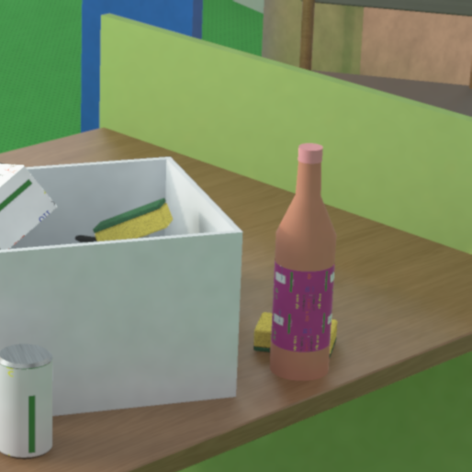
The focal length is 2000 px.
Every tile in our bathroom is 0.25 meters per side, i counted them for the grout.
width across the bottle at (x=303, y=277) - 0.07 meters
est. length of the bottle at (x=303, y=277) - 0.31 meters
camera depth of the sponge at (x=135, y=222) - 2.53 meters
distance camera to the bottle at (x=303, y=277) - 2.51 meters
